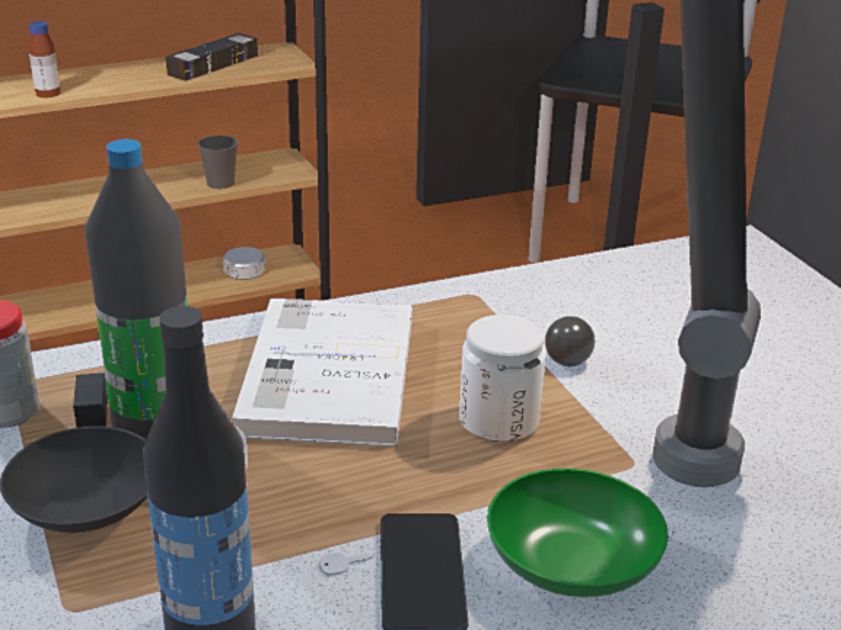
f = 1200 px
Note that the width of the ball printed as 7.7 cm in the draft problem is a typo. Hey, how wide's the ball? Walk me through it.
Depth ≈ 131.9 cm
Edges: (552, 358), (586, 324)
Span in the image = √((586 - 552)² + (358 - 324)²) = 48 px
Real span = depth × span in the image / focal length = 131.9 × 48 / 1200 = 5.3 cm
